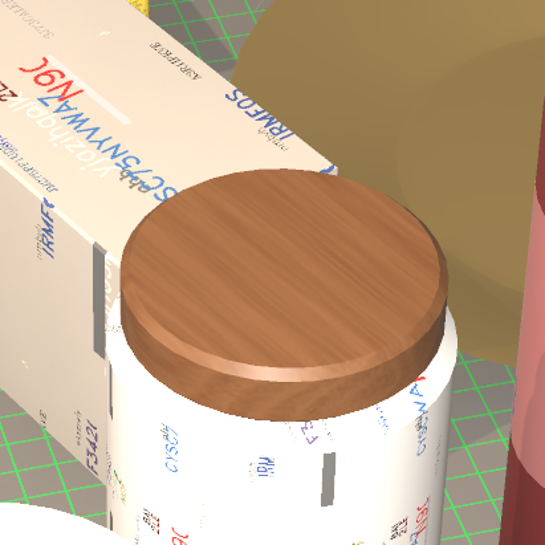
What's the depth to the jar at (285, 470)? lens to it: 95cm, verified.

95cm

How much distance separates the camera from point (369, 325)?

94.9cm

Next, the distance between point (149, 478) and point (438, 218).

31.1cm

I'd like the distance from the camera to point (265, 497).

95.7cm

